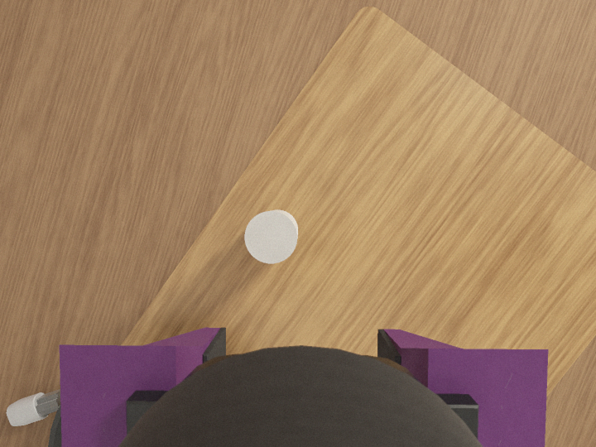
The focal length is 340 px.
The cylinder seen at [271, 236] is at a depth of 17.6 cm.
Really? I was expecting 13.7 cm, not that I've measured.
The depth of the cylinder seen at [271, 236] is 17.6 cm.
